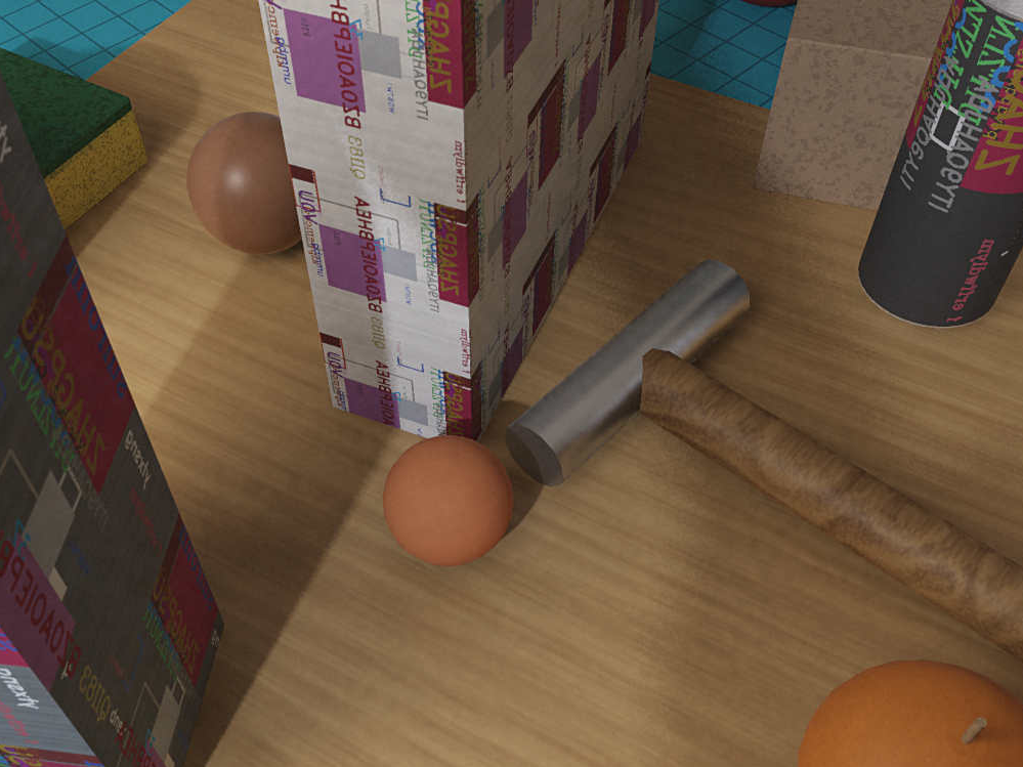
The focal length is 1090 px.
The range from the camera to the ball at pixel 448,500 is 0.337 m.
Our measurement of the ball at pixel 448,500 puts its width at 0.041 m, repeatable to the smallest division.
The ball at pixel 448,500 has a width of 0.041 m.
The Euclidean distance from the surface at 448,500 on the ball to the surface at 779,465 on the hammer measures 0.113 m.
